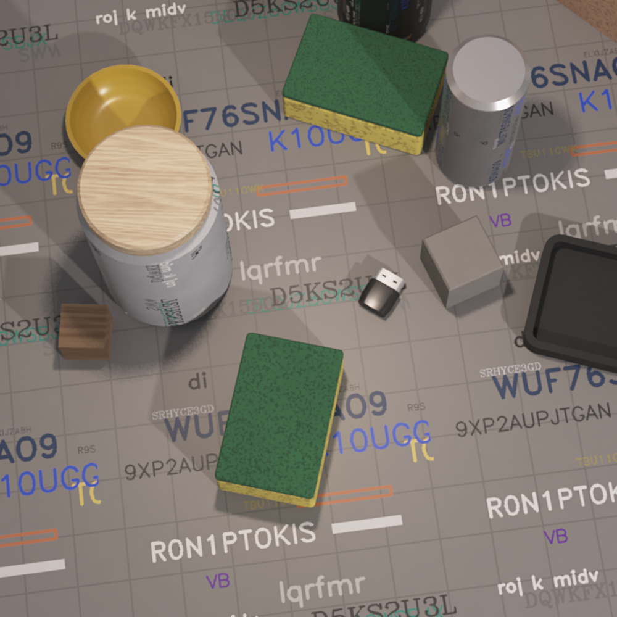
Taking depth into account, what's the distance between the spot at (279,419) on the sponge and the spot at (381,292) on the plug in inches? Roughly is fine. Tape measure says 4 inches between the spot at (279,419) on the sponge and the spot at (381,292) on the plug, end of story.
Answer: 4
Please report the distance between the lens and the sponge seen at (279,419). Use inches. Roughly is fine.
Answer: 36
